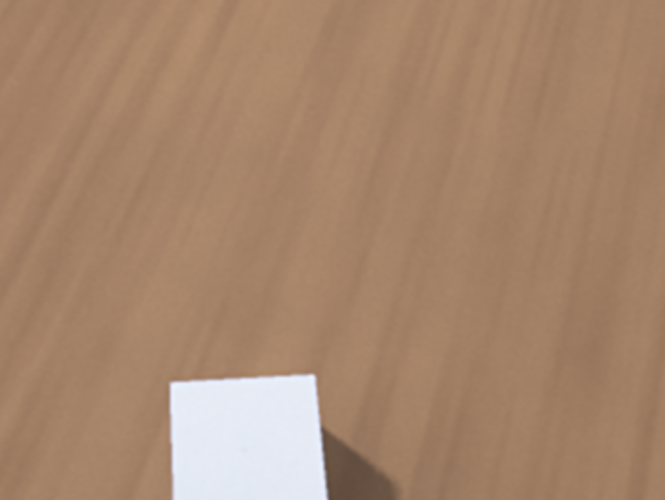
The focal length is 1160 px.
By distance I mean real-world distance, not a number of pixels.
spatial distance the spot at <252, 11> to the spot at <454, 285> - 7 cm
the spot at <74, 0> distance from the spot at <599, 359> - 12 cm
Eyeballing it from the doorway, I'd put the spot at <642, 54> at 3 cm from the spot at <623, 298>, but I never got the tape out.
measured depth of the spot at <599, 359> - 20 cm
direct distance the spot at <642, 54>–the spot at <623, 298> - 6 cm
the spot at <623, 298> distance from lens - 21 cm
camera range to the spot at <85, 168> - 21 cm
